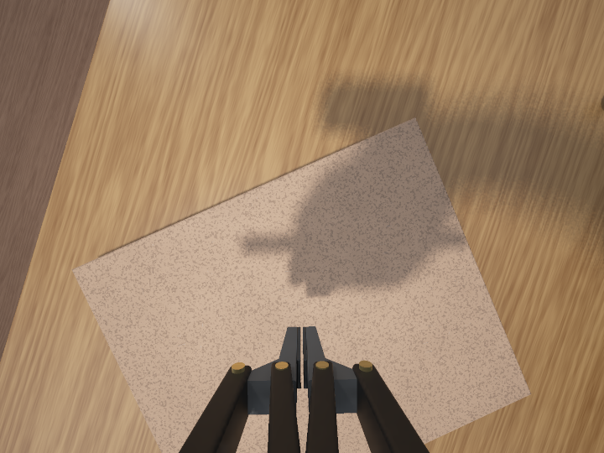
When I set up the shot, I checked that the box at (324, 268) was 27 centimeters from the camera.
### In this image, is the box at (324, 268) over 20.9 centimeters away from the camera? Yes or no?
Yes

